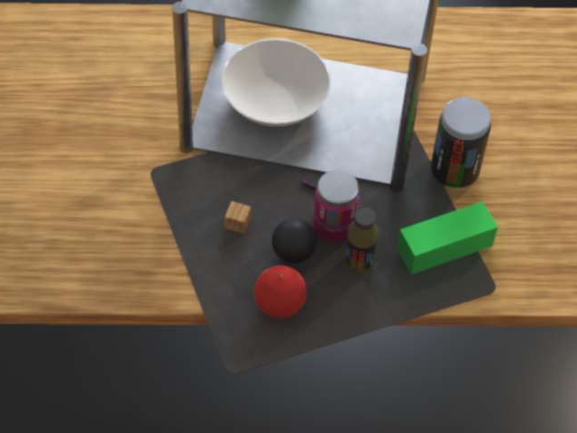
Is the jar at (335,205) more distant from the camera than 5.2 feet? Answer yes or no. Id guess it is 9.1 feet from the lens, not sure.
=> Yes
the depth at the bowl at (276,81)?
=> 7.4 feet
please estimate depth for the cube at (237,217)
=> 6.8 feet
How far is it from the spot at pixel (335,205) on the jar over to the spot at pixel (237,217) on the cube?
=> 0.5 feet
